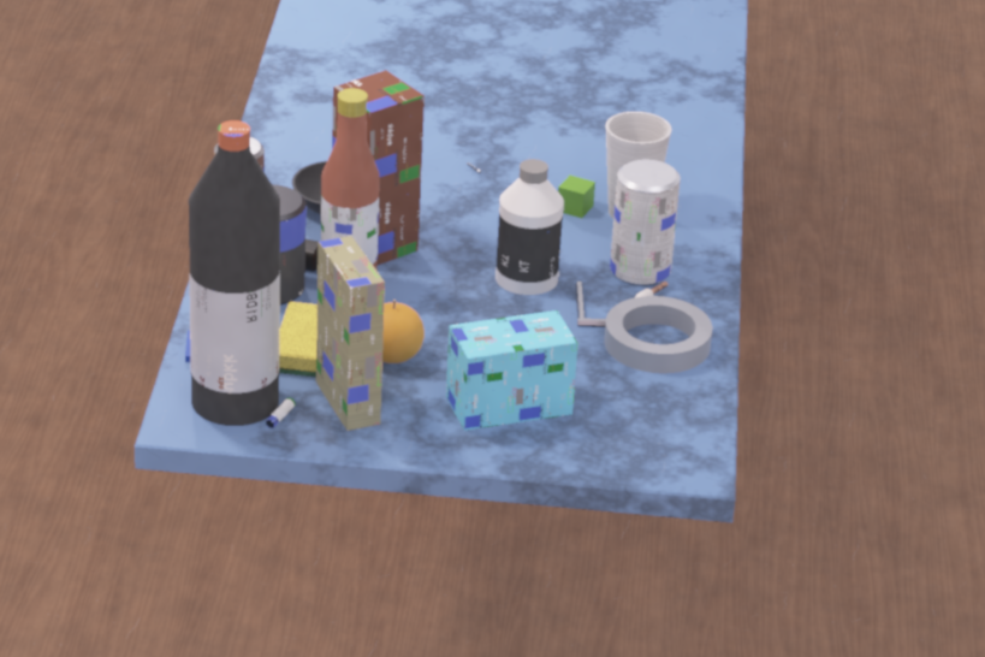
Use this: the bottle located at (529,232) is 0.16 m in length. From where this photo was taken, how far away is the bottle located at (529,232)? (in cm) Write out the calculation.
True span ≈ 16.0 cm (as stated)
Edges: (525, 294), (534, 159)
Span in pixels = sqrt((534 - 525)^2 + (294 - 159)^2) = 135 px
Focal length ≈ 2840 px
Distance from the camera = focal length * true span / span in pixels = 2840 * 16.0 / 135 = 336.6 cm
